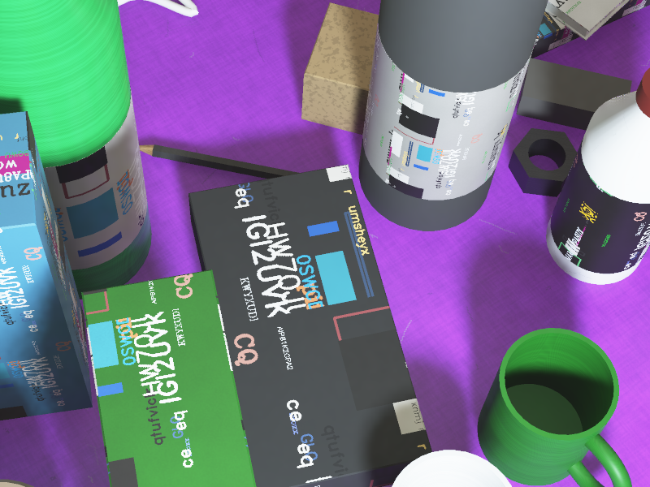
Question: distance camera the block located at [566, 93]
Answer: ~33.8 inches

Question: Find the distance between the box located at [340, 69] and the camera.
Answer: ~32.4 inches

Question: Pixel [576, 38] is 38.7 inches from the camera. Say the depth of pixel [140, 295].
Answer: ~23.7 inches

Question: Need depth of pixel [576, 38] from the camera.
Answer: 38.7 inches

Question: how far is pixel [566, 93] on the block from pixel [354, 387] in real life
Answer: ~11.3 inches

